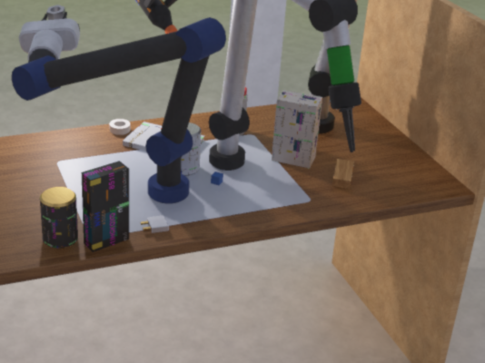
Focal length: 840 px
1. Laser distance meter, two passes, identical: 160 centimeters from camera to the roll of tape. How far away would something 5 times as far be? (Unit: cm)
800 centimeters
